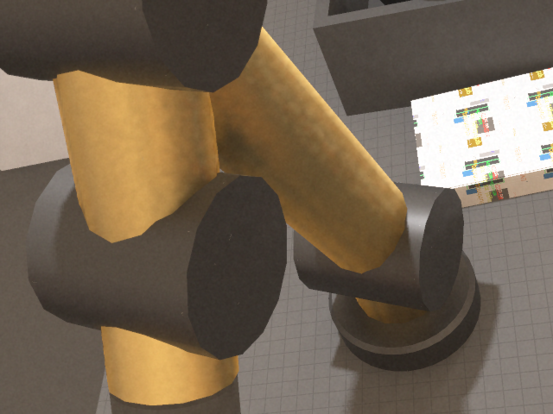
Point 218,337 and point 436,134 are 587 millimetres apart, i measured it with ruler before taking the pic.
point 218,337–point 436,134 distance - 587 millimetres
